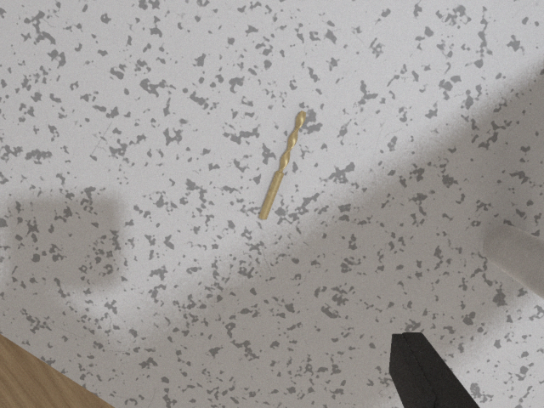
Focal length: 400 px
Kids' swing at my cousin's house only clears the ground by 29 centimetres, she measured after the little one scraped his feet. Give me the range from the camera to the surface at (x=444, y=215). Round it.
23 centimetres
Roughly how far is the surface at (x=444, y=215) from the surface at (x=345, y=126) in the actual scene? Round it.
8 centimetres
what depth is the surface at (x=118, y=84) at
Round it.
22 centimetres
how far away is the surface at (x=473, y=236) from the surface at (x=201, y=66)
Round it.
18 centimetres
